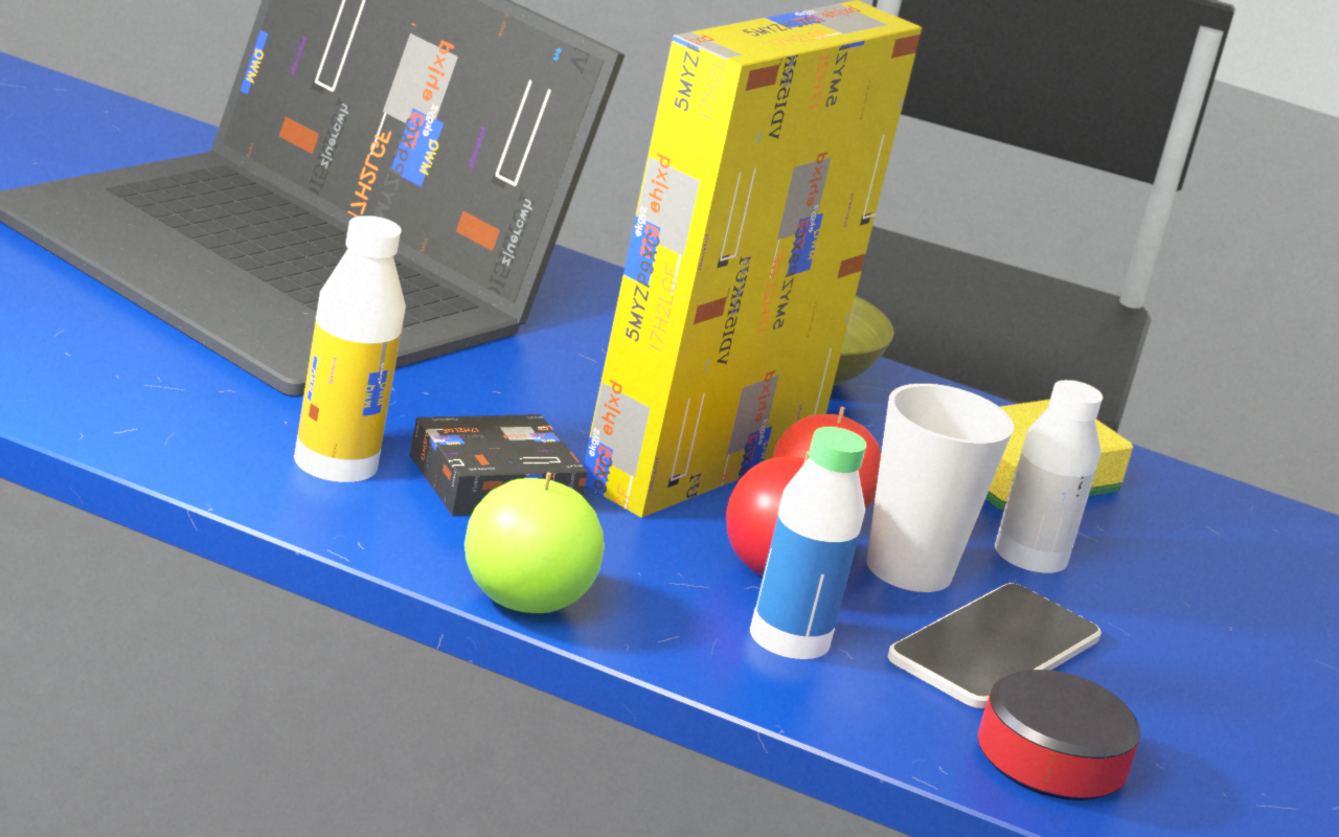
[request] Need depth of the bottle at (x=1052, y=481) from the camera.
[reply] 1.72 m.
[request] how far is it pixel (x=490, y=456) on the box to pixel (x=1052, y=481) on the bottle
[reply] 0.35 m.
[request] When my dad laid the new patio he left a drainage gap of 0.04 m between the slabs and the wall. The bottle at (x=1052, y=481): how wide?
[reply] 0.05 m.
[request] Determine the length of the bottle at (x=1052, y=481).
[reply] 0.12 m.
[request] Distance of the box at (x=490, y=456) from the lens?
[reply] 1.68 m.
